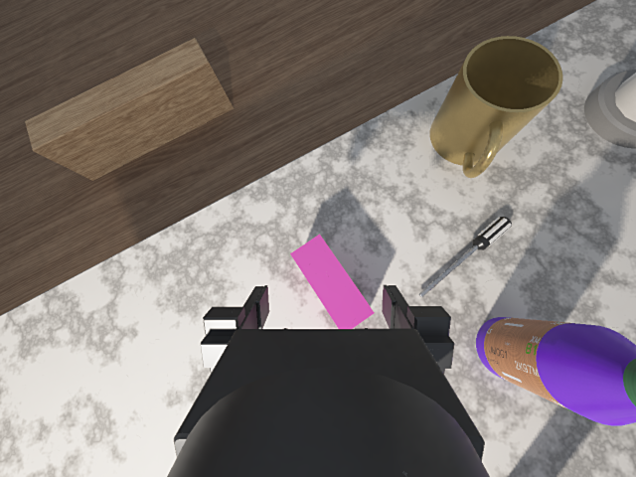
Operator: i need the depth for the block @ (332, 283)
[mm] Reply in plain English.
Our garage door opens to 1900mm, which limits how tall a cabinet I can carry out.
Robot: Relative to the camera, the block @ (332, 283) sits at a depth of 229mm.
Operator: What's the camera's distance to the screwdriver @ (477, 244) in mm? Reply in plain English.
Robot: The depth of the screwdriver @ (477, 244) is 264mm.
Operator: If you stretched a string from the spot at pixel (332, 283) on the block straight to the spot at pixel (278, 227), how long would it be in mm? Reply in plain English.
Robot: Between the spot at pixel (332, 283) on the block and the spot at pixel (278, 227), the distance is 105mm.
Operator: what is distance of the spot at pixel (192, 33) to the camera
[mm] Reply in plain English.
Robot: The camera is separated from the spot at pixel (192, 33) by 1594mm.
